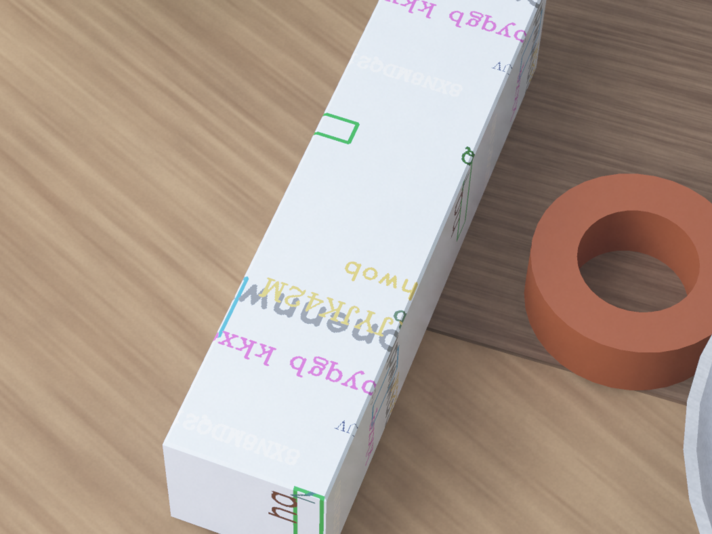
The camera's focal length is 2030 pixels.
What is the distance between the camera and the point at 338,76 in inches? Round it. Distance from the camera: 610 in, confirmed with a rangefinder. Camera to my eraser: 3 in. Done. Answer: 610 in can't be right. It looks like about 23 in.
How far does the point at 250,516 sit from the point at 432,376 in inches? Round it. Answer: Just about 3 in.
